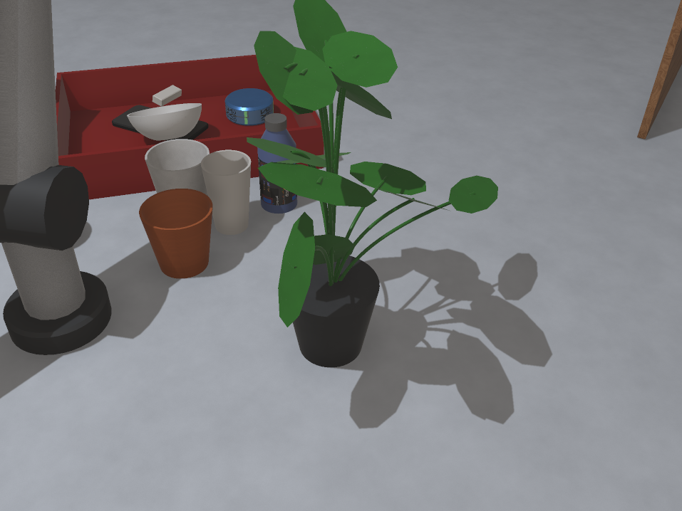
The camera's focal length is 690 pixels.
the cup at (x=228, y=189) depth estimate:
90.2 centimeters.
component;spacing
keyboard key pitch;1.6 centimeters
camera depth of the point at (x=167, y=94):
117.2 centimeters.
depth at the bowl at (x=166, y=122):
106.5 centimeters.
